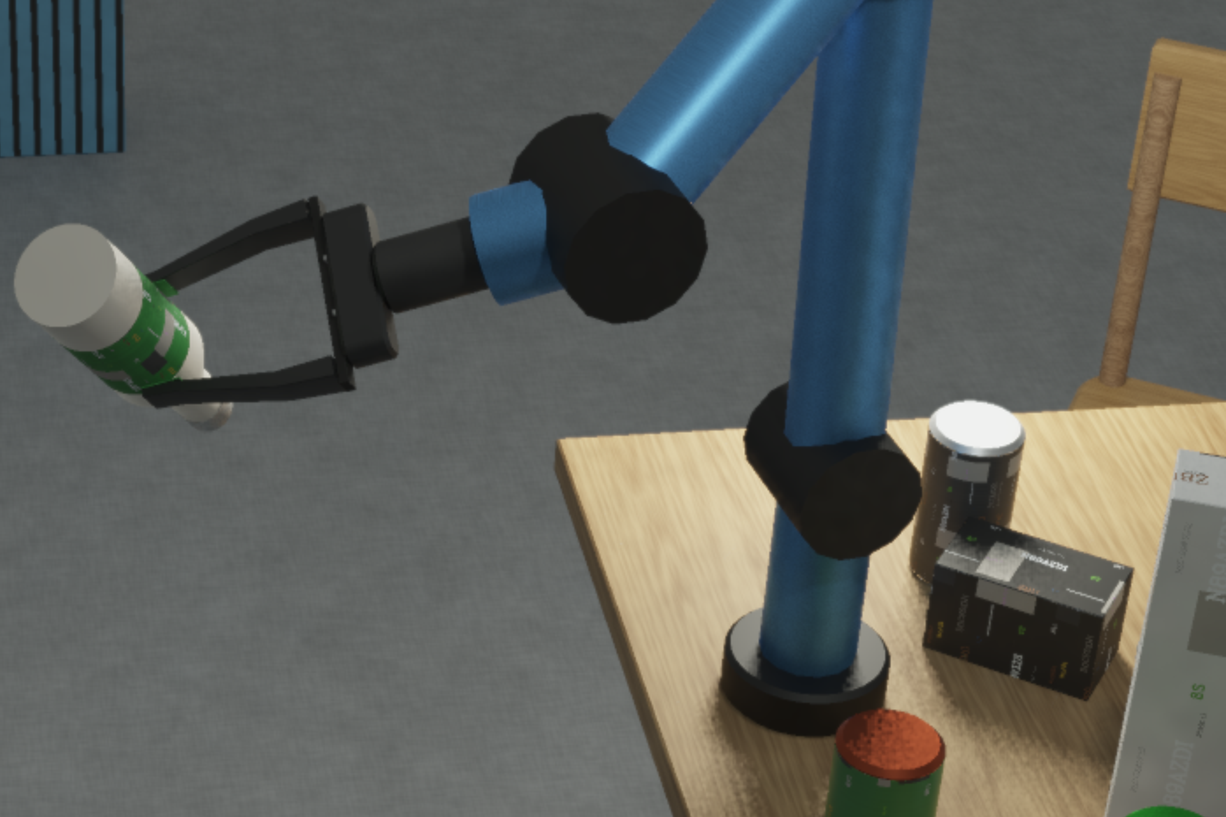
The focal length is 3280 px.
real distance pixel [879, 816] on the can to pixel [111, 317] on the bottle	0.56m
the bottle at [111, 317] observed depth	1.78m
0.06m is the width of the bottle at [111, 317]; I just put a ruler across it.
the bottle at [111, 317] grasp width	0.06m
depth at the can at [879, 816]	2.02m
